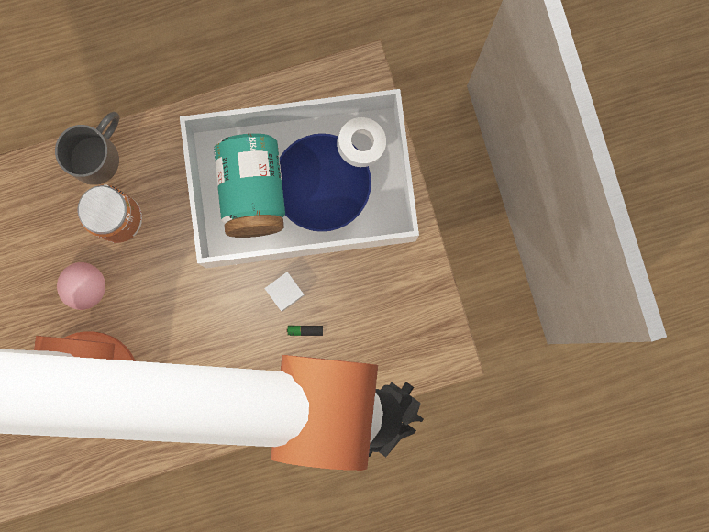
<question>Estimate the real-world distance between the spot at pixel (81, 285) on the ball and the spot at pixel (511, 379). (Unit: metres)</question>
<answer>1.1 meters.</answer>
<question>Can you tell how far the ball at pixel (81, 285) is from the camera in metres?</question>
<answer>2.1 meters.</answer>
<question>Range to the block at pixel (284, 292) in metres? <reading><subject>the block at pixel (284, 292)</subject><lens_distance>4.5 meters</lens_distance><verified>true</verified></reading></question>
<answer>4.5 meters.</answer>
